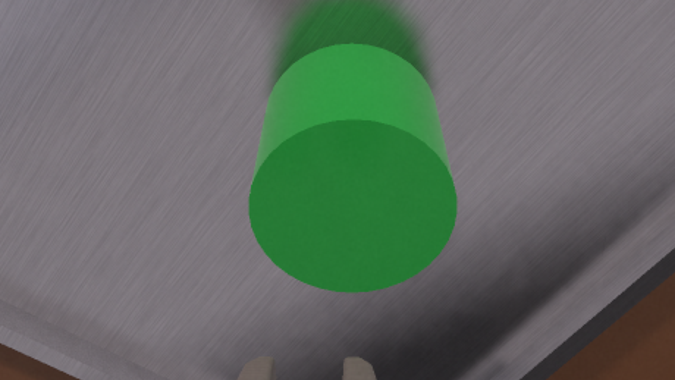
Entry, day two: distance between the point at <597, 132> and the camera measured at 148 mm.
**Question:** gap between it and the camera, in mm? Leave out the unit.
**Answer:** 148

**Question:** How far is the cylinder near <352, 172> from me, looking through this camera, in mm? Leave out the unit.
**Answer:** 119

